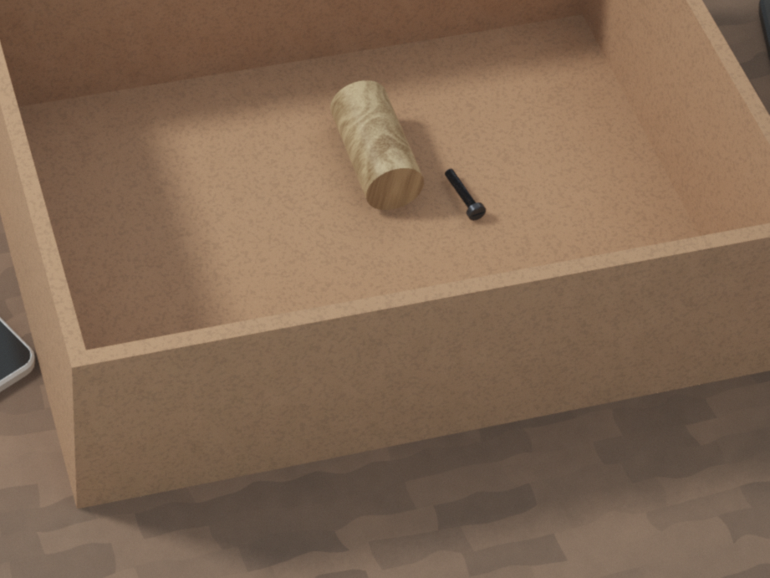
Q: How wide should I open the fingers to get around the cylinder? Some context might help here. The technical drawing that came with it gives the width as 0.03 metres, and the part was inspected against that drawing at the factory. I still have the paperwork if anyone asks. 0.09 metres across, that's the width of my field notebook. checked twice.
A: 0.03 metres
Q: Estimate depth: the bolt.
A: 1.14 metres
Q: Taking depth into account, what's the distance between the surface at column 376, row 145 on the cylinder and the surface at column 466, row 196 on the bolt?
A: 0.05 metres
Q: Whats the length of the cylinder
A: 0.07 metres
